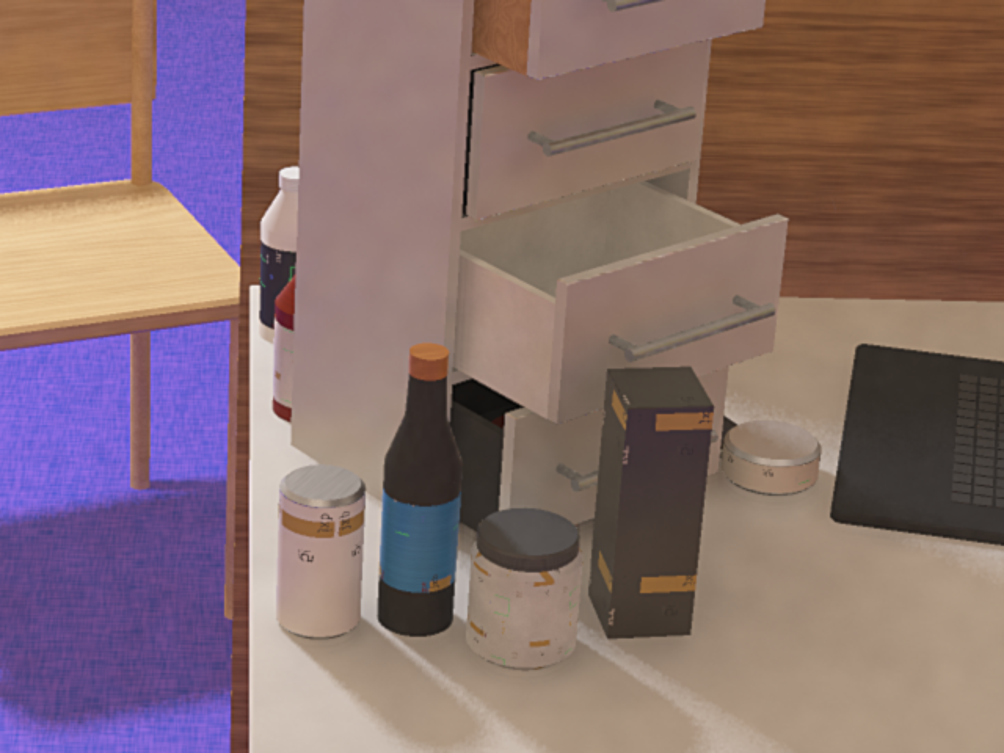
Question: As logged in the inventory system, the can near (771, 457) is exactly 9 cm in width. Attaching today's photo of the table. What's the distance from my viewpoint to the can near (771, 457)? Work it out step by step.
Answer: Real size ≈ 9.0 cm (your figure)
Opposite edges: (722, 458), (819, 458)
Size in pixels = 819 - 722 = 97 px
Focal length ≈ 2780 px
Distance = focal length × real size / size in pixels = 2780 × 9.0 / 97 = 257.9 cm
